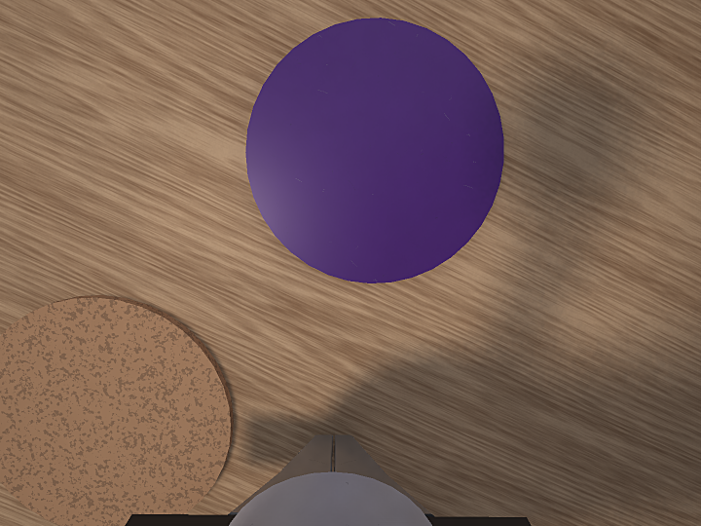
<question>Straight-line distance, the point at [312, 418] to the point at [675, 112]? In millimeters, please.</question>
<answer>172 mm</answer>
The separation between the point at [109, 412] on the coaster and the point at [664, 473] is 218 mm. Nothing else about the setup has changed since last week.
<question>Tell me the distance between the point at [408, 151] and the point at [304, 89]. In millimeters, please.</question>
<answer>41 mm</answer>
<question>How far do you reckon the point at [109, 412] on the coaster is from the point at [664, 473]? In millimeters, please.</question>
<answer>218 mm</answer>
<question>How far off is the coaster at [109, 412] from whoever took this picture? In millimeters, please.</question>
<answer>164 mm</answer>
